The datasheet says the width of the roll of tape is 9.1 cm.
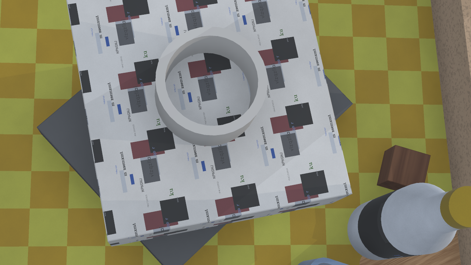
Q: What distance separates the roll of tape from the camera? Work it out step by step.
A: True span ≈ 9.1 cm (as stated)
Opposite edges: (155, 83), (267, 89)
Span in pixels = √((267 - 155)² + (89 - 83)²) = 112 px
Focal length ≈ 780 px
Distance from the camera = focal length · true span / span in pixels = 780 · 9.1 / 112 = 63.4 cm
